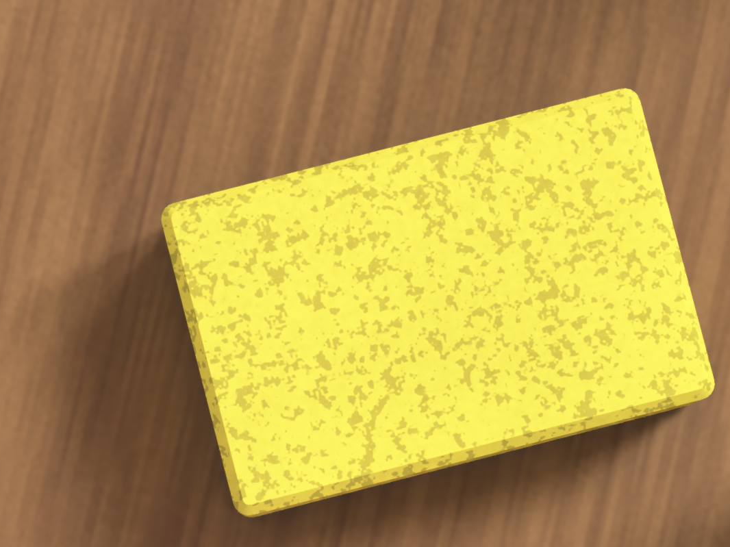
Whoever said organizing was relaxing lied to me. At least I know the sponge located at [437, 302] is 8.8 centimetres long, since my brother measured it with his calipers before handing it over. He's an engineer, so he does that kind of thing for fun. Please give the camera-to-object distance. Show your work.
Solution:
Real size ≈ 8.8 cm, as given
Opposite edges: (198, 364), (676, 241)
Size in pixels = √((676 - 198)² + (364 - 241)²) = 494 px
Focal length ≈ 3890 px
Depth = focal length · real size / size in pixels = 3890 · 8.8 / 494 = 69.3 cm
